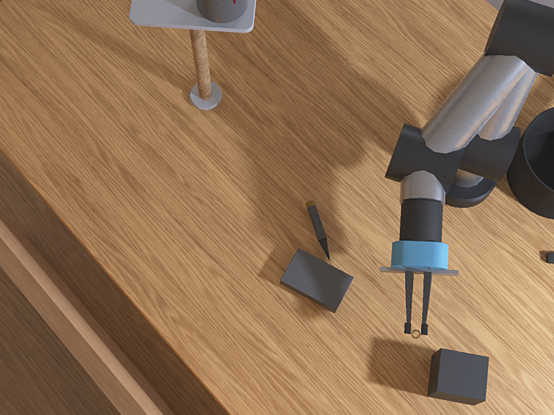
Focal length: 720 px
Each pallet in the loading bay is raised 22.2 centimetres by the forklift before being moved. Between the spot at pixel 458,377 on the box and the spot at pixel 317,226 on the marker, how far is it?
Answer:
About 32.6 centimetres
